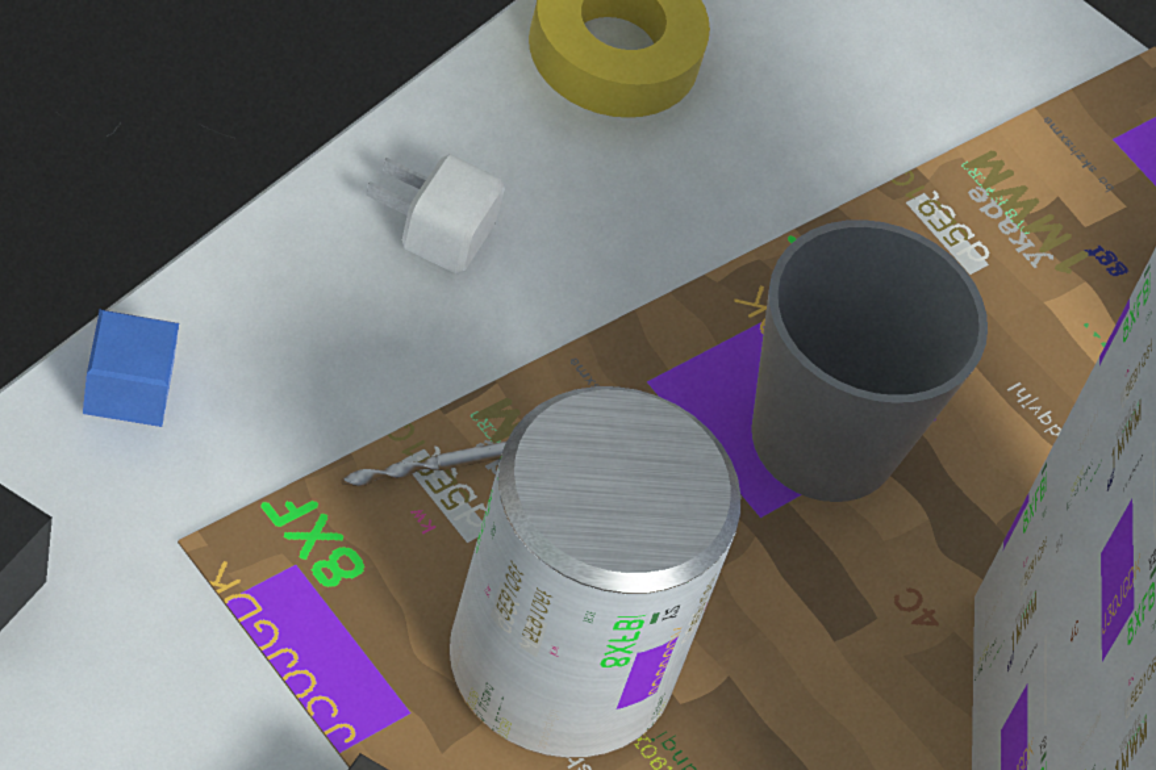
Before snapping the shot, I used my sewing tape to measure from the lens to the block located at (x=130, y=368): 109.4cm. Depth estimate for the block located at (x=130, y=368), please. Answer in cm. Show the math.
Depth ≈ 109.4 cm, as given
So the depth is 109.4 cm.
